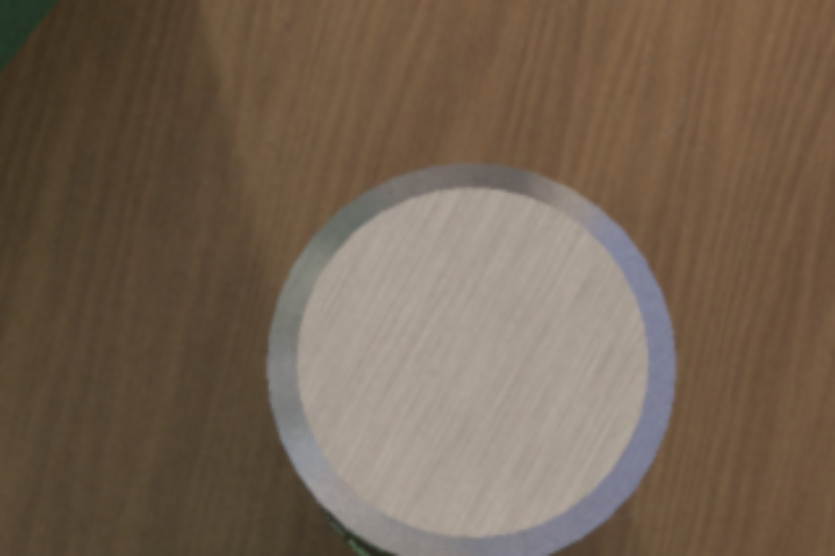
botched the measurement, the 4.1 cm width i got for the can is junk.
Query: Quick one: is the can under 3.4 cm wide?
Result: no
